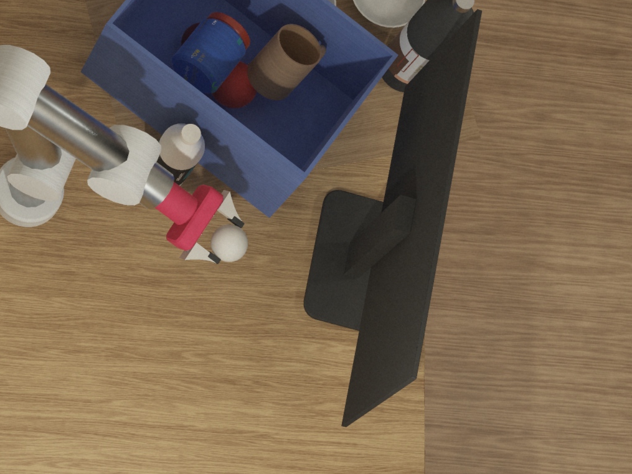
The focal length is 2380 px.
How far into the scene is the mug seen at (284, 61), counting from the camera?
3.7 m

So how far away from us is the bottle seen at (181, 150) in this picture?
3.62 m

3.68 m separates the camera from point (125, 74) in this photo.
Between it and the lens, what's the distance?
3.68 m

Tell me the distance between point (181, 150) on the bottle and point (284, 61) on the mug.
0.23 m

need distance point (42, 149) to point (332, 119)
0.61 m

